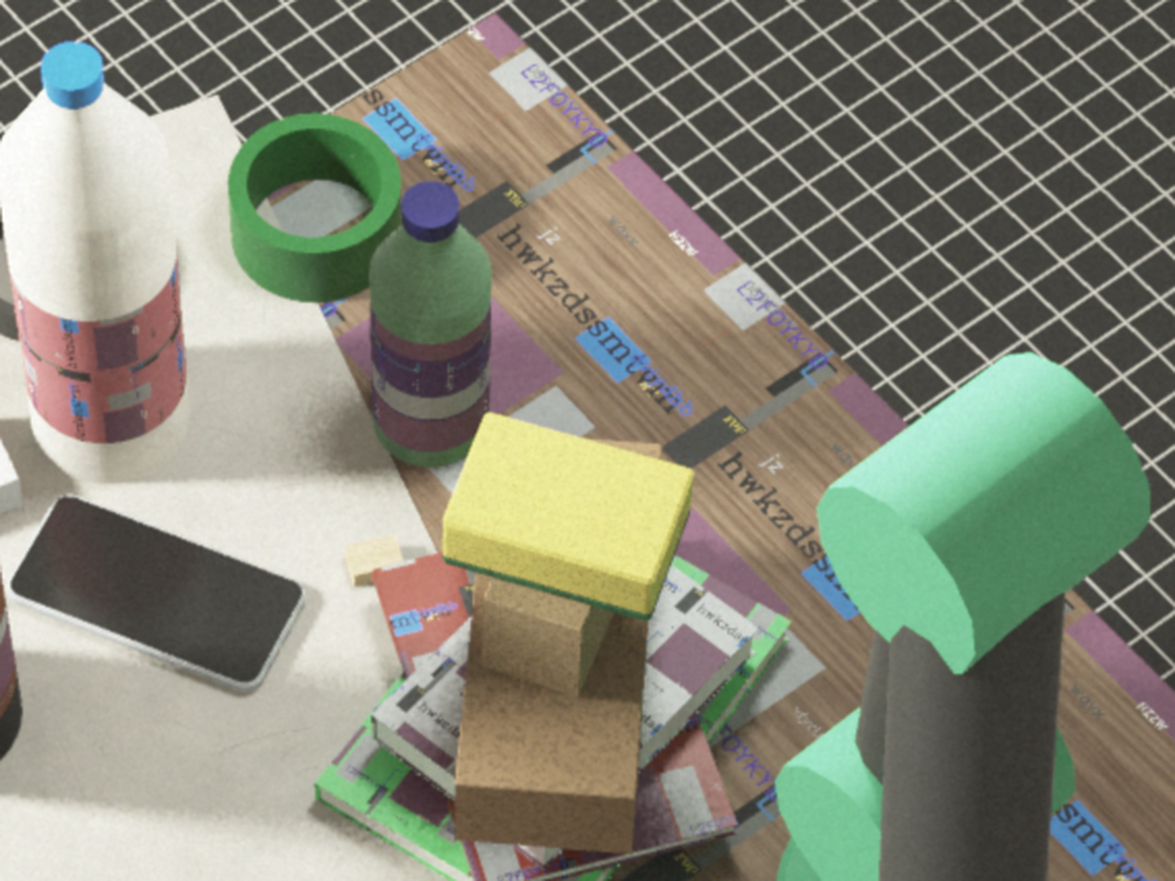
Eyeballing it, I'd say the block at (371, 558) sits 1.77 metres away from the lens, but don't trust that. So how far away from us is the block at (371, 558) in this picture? Maybe 2.38 metres.
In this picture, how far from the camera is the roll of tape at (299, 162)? It's roughly 2.51 metres from the lens.
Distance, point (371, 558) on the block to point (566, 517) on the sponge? Roughly 0.25 metres in a straight line.
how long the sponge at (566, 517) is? close to 0.11 metres
